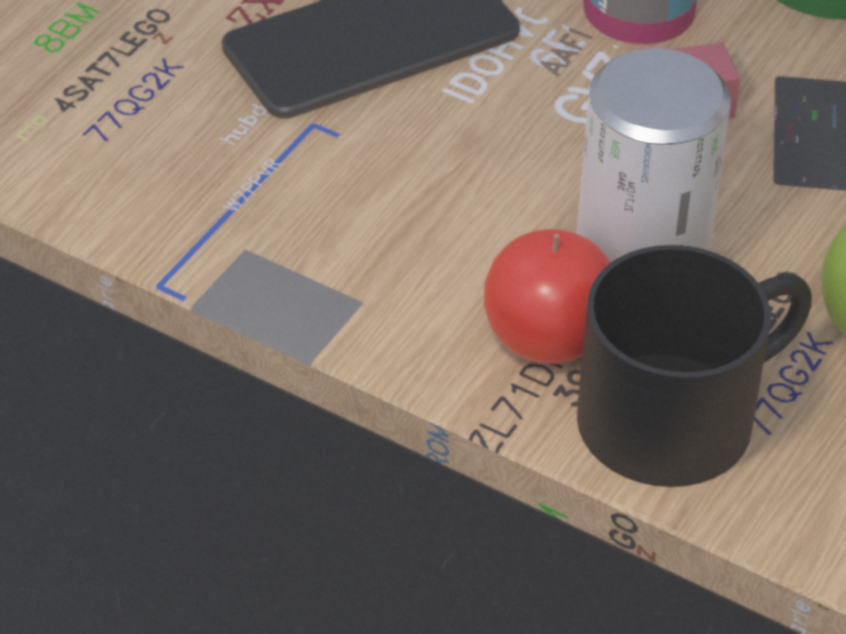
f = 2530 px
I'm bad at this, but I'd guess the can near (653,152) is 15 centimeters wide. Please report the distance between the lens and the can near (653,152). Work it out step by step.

Real span ≈ 6.4 cm
Edge pixels: (584, 150), (721, 162)
Span in the image = sqrt((721 - 584)^2 + (162 - 150)^2) = 138 px
Distance from the camera = focal length * real span / span in the image = 2530 * 6.4 / 138 = 117.3 cm
